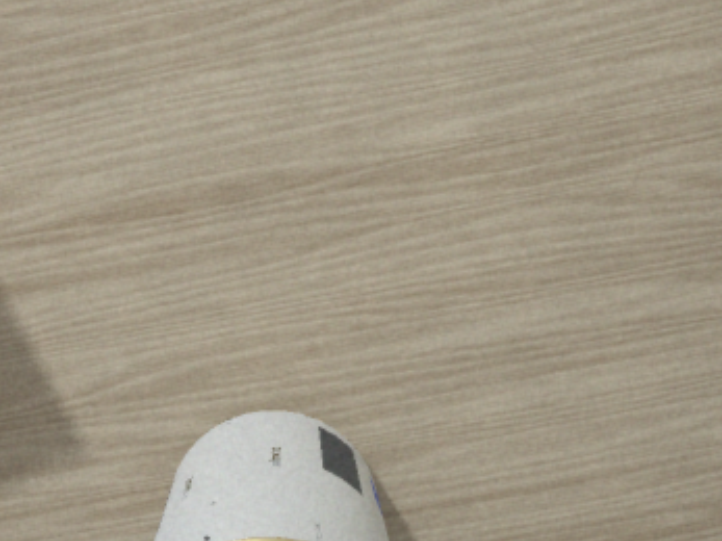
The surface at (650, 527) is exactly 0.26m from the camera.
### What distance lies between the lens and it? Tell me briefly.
Seen from the camera, the surface at (650, 527) lies at a depth of 0.26m.

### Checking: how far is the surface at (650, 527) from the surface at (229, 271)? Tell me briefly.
The straight-line distance between the surface at (650, 527) and the surface at (229, 271) is 0.14m.

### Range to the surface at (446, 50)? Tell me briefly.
Measured from the camera, the surface at (446, 50) is 0.235m away.

